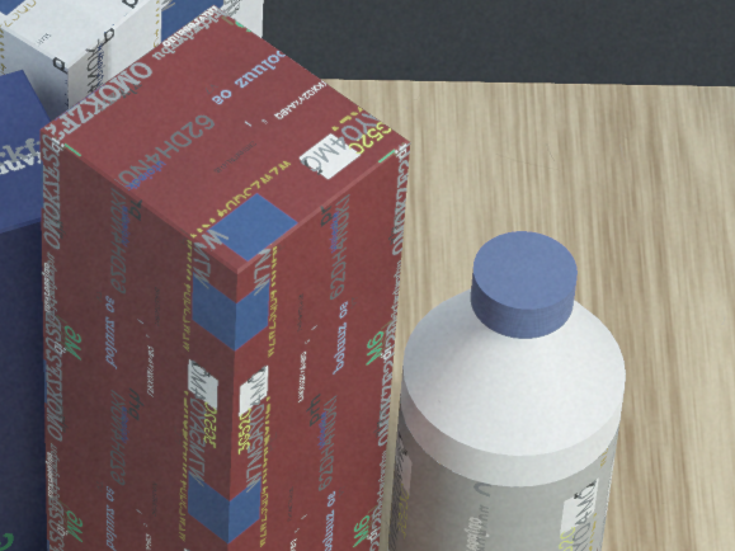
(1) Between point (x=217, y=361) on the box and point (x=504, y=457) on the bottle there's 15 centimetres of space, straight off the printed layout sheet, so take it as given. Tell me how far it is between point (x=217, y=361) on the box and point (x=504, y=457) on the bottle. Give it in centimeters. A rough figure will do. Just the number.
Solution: 15
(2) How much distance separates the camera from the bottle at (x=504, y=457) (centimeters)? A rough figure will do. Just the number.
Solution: 161
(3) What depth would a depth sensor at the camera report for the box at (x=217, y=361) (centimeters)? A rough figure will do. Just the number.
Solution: 151
